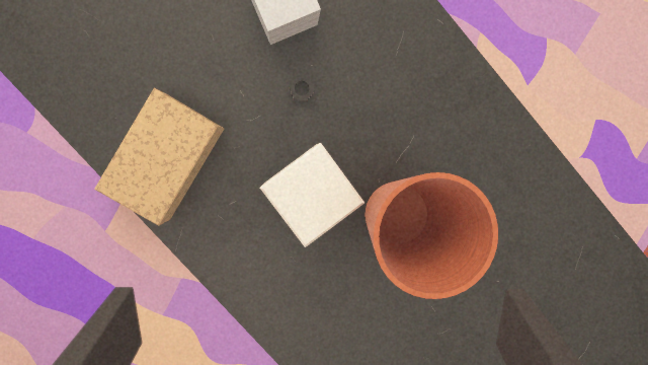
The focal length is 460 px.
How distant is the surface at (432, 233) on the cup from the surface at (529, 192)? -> It comes to 8.7 centimetres.
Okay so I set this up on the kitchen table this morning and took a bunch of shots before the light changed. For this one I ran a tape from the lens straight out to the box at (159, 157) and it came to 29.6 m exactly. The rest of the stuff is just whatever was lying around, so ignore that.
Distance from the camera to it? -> I think there's been a mix-up: it looks like 29.6 centimetres, not 29.6 m.
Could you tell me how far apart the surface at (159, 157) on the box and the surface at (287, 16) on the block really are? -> roughly 12.2 centimetres
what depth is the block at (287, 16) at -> 29.1 centimetres or so.
